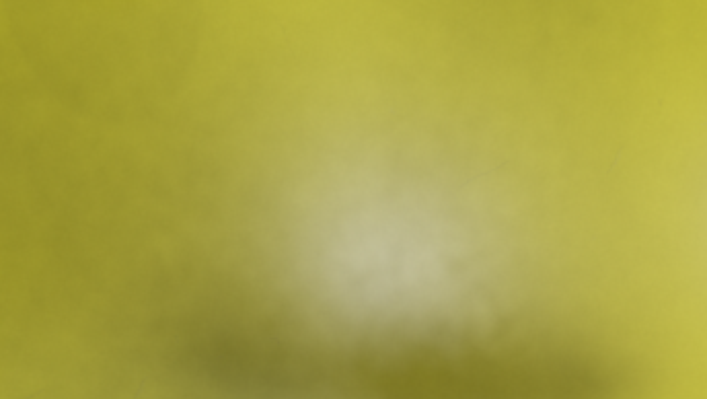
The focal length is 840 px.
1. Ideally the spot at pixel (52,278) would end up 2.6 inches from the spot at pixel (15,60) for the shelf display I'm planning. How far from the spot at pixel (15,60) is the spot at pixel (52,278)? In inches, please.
2.7 inches
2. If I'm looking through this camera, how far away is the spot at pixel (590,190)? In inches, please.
9.6 inches
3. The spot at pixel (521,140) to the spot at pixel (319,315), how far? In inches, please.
3.2 inches
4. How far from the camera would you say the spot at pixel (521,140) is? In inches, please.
9.7 inches
